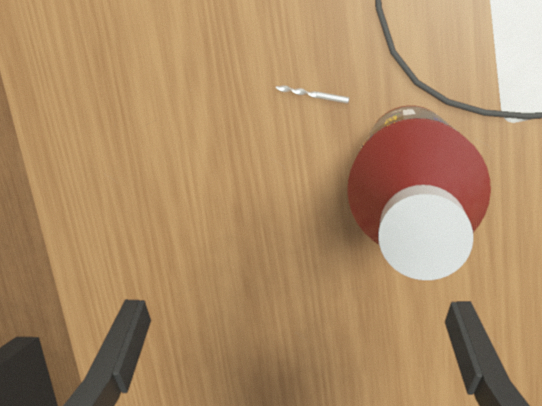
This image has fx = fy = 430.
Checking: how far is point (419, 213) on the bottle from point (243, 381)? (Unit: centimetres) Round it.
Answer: 36
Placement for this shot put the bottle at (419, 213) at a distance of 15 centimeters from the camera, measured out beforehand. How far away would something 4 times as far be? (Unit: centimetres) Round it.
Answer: 60
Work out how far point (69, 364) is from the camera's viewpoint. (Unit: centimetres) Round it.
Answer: 186
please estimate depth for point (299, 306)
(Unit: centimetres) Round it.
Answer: 43
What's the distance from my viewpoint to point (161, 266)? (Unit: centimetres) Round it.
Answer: 47
